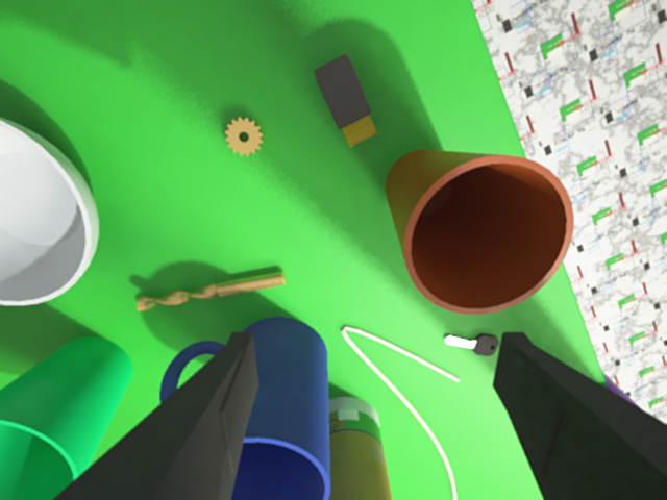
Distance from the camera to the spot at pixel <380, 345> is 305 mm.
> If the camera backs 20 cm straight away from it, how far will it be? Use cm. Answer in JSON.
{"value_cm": 50.5}
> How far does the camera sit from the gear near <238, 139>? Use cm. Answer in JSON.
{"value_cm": 23.1}
